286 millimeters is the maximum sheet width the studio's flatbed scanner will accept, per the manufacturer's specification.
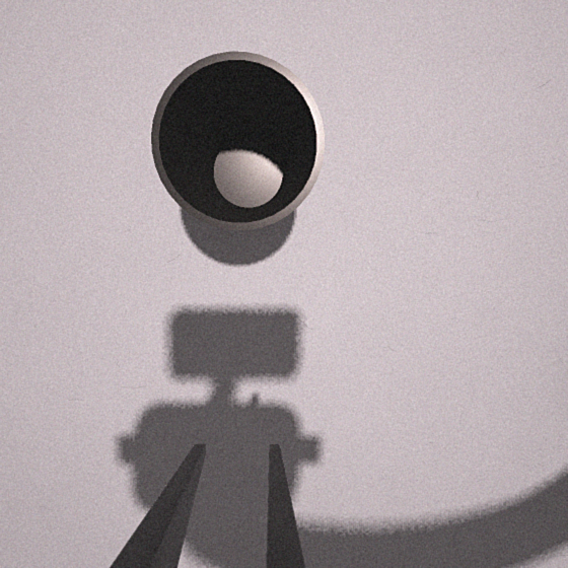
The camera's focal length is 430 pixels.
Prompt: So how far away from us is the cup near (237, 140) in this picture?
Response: Around 259 millimeters.

